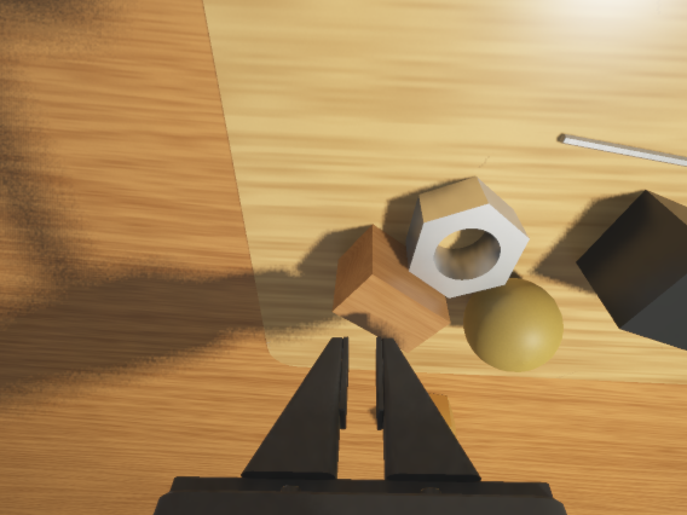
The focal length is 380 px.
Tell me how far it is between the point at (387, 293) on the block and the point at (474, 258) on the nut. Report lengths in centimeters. 4.3
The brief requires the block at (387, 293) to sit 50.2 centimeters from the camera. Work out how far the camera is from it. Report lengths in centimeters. 13.7
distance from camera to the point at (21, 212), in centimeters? 16.7
